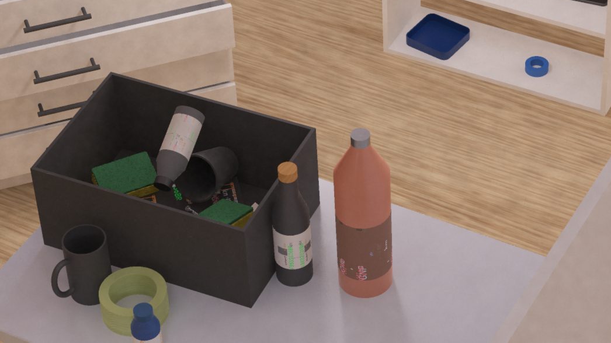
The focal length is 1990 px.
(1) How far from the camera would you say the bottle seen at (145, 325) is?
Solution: approx. 3.01 m
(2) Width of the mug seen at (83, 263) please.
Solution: approx. 0.08 m
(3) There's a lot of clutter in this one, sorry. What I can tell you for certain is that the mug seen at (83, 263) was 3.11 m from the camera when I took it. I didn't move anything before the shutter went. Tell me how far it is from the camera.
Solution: 3.11 m
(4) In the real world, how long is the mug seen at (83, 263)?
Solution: approx. 0.13 m
